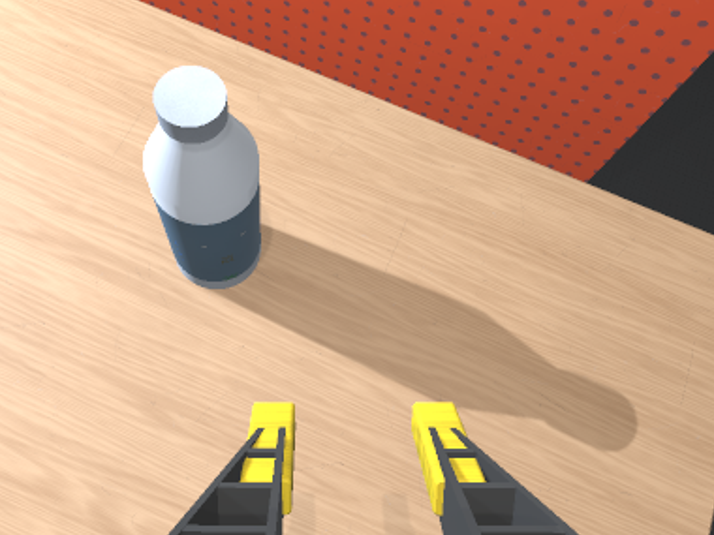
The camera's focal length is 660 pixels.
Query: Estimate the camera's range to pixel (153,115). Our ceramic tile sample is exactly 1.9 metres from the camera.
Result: 0.447 metres
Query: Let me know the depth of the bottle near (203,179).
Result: 0.289 metres
